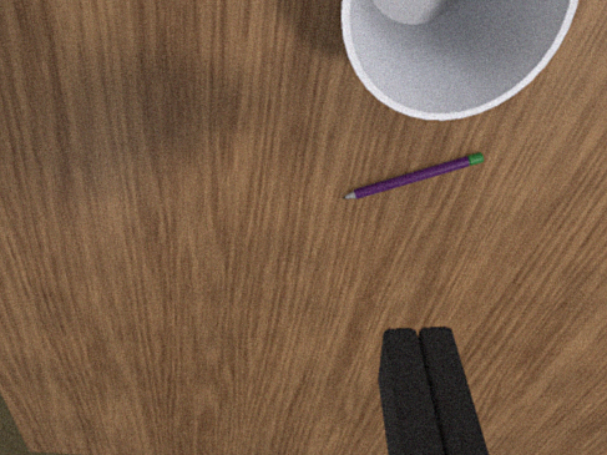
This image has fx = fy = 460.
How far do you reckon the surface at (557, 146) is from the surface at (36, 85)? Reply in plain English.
A straight line from the surface at (557, 146) to the surface at (36, 85) would be 13 inches long.
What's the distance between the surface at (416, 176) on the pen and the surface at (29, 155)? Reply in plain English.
In the real scene, the surface at (416, 176) on the pen and the surface at (29, 155) are separated by 10.1 inches, point to point.
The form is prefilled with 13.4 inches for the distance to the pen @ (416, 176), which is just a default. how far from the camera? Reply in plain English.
Relative to the camera, the pen @ (416, 176) sits at a depth of 12.2 inches.
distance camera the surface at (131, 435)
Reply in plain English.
The camera is separated from the surface at (131, 435) by 21.9 inches.
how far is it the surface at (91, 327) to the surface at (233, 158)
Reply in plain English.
As the crow flies, the surface at (91, 327) to the surface at (233, 158) is 9 inches.
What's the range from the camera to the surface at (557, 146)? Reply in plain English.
The distance from the camera to the surface at (557, 146) is 11.9 inches.
